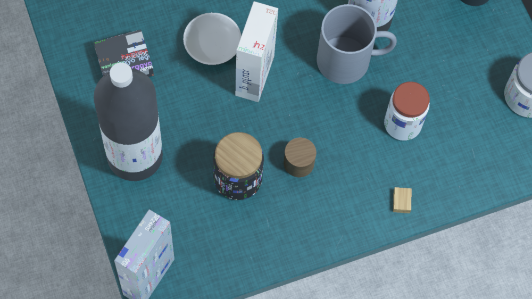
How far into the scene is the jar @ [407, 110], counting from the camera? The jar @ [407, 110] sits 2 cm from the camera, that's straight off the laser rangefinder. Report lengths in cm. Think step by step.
2 cm can't be right, so I'll go by the picture.
Actual size ≈ 5.8 cm
Endpoints: (388, 104), (425, 117)
Size in pixels = √((425 - 388)² + (117 - 104)²) = 39 px
Focal length ≈ 1310 px
Depth = focal length · actual size / size in pixels = 1310 · 5.8 / 39 = 194.8 cm
